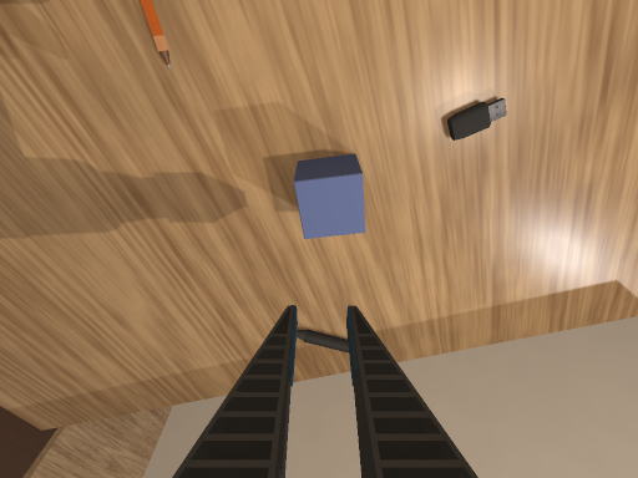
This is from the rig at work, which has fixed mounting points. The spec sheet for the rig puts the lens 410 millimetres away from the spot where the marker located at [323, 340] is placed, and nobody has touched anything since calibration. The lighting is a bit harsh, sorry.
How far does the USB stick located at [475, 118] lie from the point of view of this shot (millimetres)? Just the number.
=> 256
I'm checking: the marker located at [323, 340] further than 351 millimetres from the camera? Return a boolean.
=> true
